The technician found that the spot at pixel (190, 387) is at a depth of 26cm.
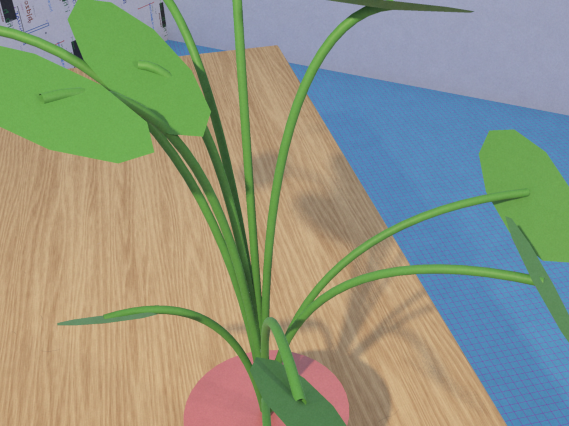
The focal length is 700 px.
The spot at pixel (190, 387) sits 26cm from the camera.
